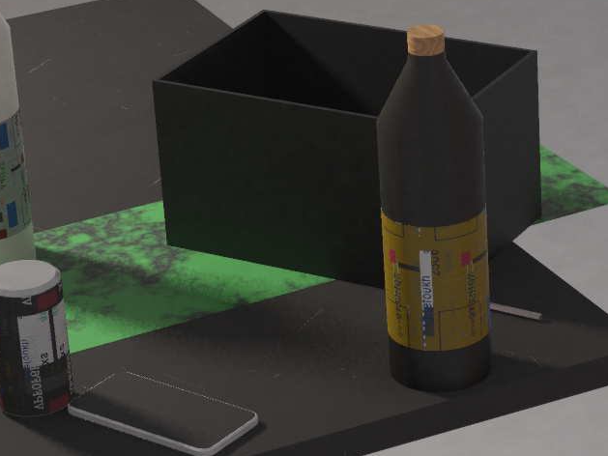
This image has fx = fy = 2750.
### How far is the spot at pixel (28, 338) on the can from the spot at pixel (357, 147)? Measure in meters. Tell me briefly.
Roughly 0.36m in a straight line.

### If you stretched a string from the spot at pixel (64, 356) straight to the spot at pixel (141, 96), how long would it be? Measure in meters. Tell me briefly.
Somewhere around 0.7m.

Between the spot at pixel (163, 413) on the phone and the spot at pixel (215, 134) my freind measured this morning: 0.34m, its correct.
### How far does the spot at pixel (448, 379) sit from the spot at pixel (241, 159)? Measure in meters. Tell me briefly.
I get 0.34m.

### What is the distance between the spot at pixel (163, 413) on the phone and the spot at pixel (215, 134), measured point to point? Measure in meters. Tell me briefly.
It's 0.34m, as stated.

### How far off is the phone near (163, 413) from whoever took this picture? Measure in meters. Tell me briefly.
Depth: 2.31m.

